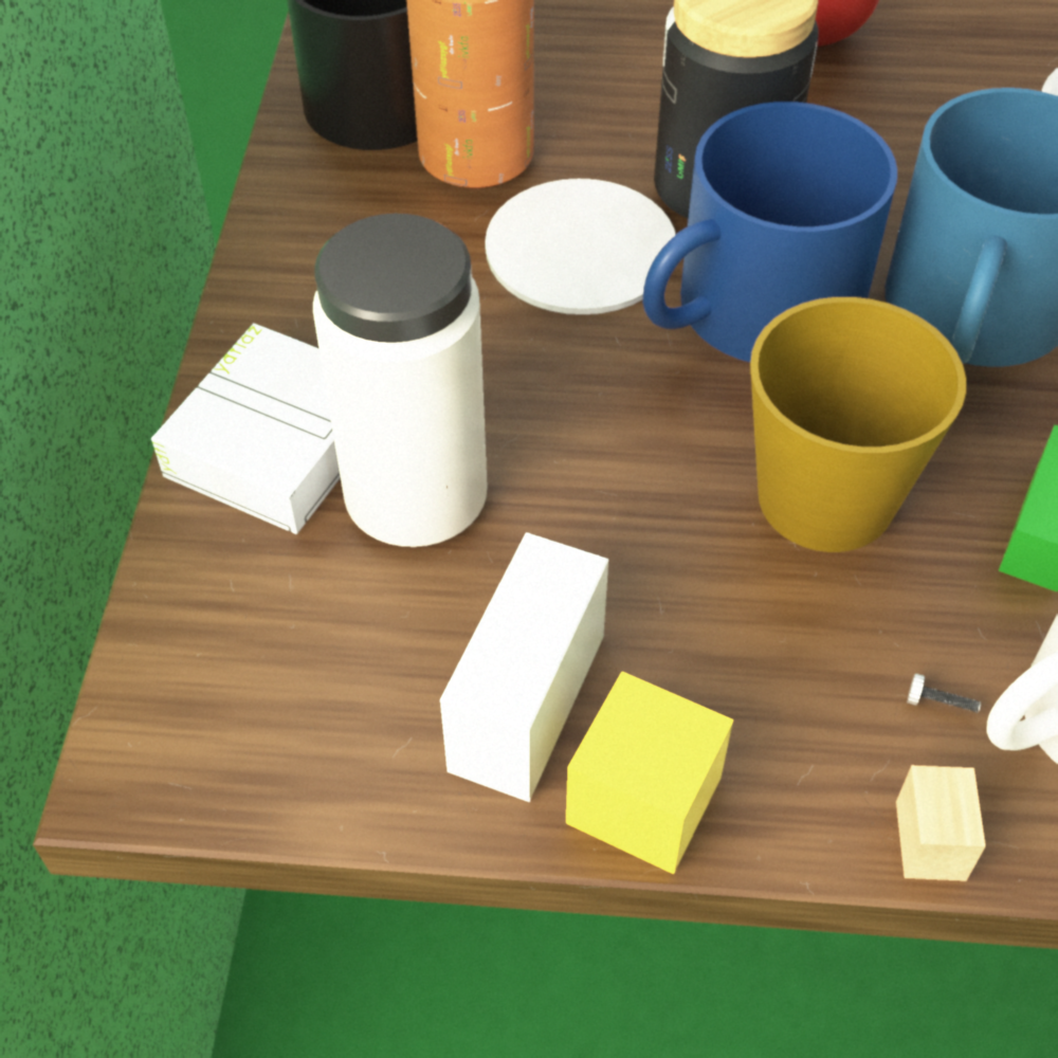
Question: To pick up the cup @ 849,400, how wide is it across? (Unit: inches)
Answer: 3.1 in

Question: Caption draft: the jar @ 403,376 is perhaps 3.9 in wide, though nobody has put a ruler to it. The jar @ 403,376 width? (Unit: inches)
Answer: 2.4 in

